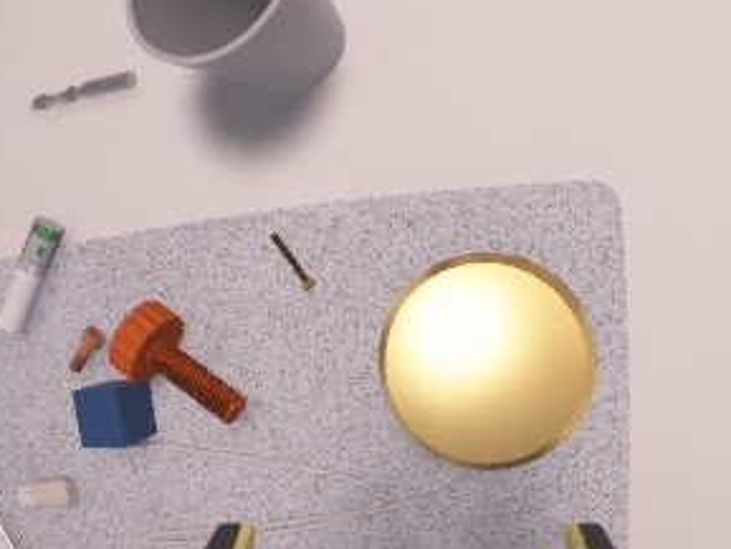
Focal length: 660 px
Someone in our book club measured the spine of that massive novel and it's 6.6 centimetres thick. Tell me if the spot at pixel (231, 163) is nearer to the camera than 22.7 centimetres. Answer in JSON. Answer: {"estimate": false}
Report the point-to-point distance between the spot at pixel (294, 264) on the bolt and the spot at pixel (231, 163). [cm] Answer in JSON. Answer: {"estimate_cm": 6.1}
